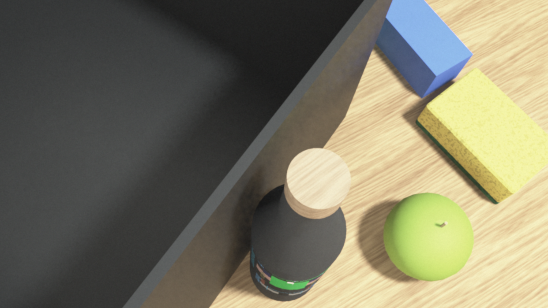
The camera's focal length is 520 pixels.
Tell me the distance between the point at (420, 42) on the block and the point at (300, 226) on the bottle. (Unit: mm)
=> Straight line: 301 mm.
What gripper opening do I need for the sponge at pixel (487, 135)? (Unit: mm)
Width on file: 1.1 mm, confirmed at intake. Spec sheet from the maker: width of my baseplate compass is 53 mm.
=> Roughly 109 mm. The 1.1 mm figure must have the wrong number or unit.
